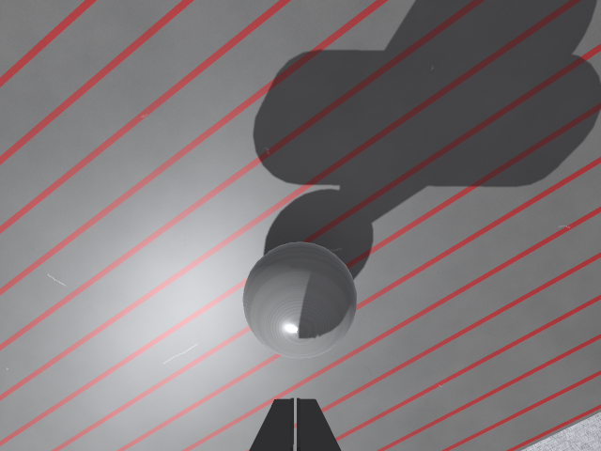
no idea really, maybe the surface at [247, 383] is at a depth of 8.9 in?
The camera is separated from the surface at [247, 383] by 9.5 in.
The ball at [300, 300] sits 6.4 in from the camera.
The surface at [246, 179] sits 7.9 in from the camera.
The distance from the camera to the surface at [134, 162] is 7.8 in.
